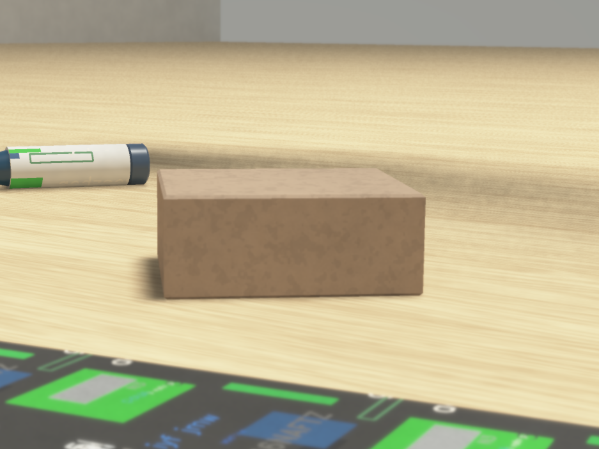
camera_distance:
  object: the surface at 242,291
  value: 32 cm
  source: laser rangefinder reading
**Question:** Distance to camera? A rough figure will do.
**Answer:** 32 cm.

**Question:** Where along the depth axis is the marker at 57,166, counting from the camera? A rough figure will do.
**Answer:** About 52 cm.

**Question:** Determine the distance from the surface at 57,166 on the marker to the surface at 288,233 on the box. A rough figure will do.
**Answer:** About 23 cm.

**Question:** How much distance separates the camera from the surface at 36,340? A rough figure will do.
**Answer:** About 28 cm.

